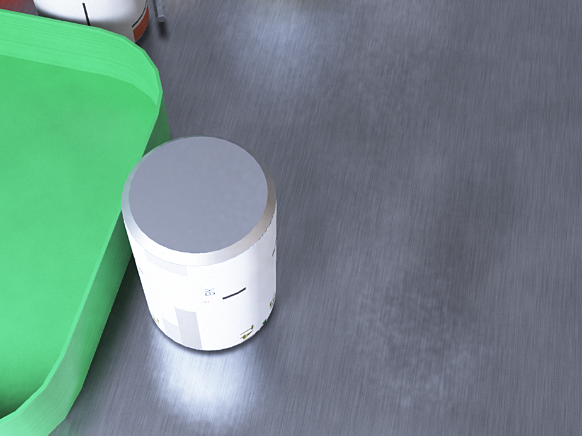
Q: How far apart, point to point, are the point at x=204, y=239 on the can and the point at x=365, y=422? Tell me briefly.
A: Approximately 14.6 centimeters.
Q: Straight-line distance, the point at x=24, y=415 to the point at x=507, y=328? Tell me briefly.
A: roughly 26.8 centimeters
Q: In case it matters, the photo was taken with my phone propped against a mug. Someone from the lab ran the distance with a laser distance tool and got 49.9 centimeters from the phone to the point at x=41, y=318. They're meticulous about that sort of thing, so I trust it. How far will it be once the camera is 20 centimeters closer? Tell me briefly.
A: That would be 29.9 centimeters.
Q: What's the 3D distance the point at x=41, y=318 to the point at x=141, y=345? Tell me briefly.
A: 5.9 centimeters
